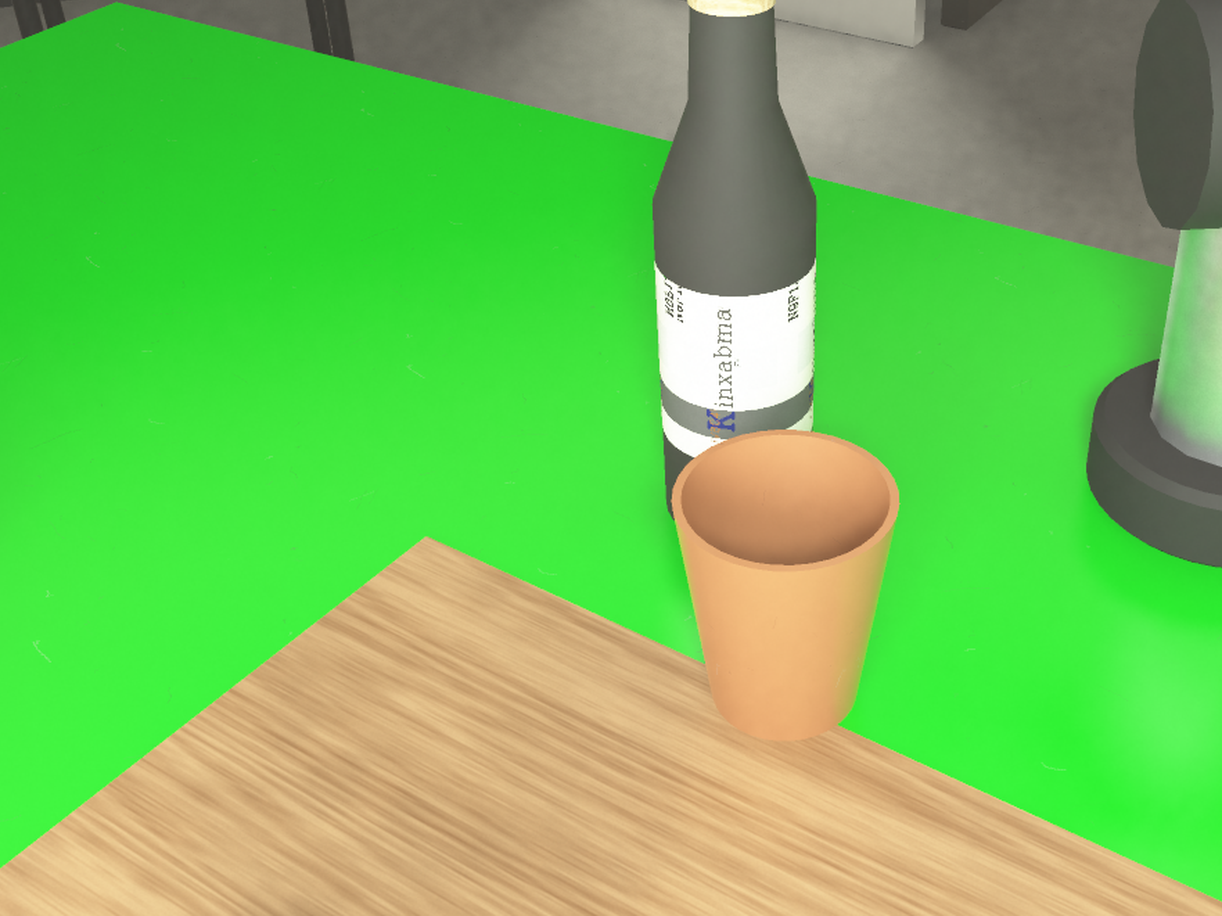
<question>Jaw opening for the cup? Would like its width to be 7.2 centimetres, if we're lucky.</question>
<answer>Roughly 6.4 centimetres.</answer>
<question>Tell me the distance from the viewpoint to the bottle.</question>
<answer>It's 55 centimetres away.</answer>
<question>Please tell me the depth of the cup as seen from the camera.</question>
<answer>Maybe 49.8 centimetres.</answer>
